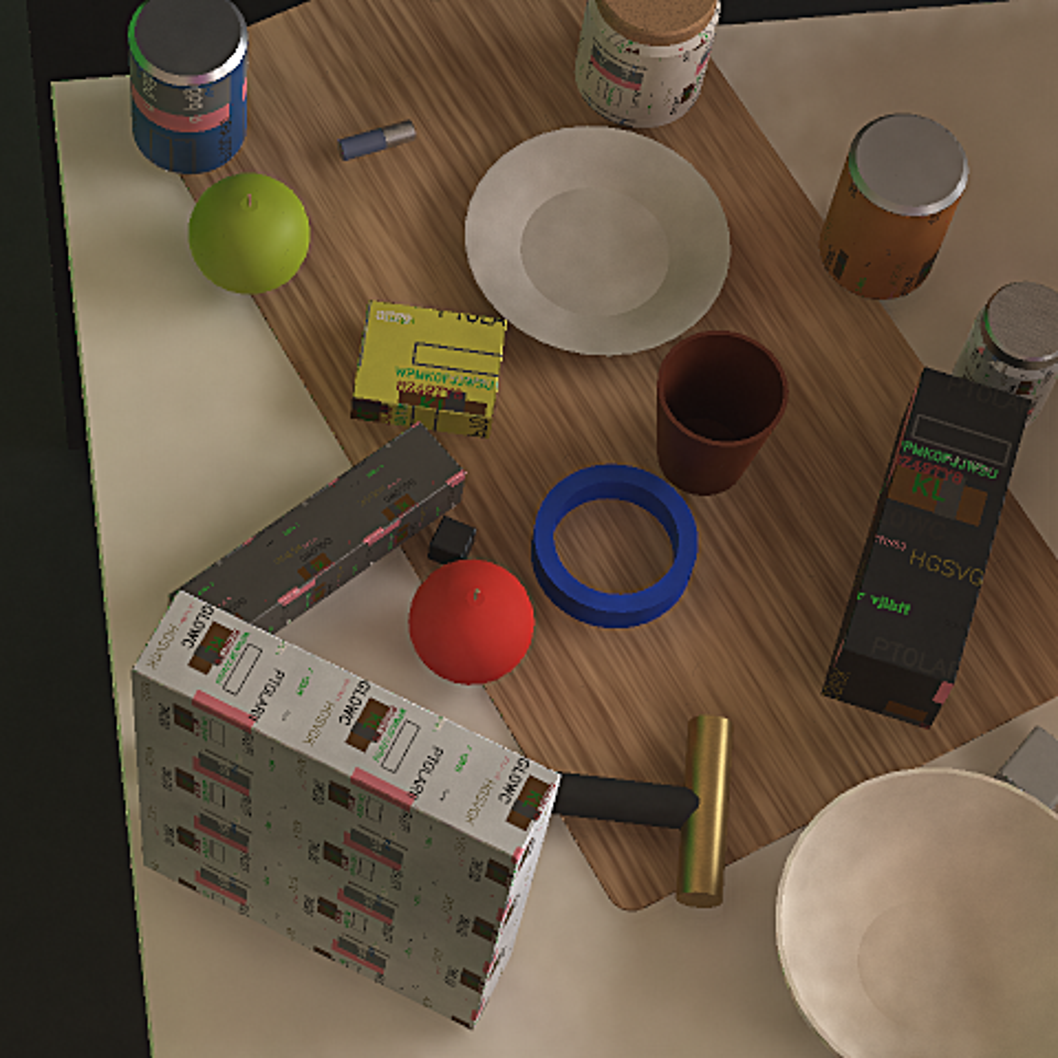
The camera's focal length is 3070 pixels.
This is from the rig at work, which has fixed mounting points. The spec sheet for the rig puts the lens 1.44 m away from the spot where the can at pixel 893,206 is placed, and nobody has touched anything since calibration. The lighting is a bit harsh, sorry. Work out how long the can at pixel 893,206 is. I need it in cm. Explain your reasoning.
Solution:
Distance ≈ 144.0 cm (as stated)
Edge pixels: (862, 297), (924, 117)
Size in pixels = √((924 − 862)² + (297 − 117)²) = 190 px
Real size = distance × size in pixels ÷ focal length = 144.0 × 190 ÷ 3070 = 8.9 cm
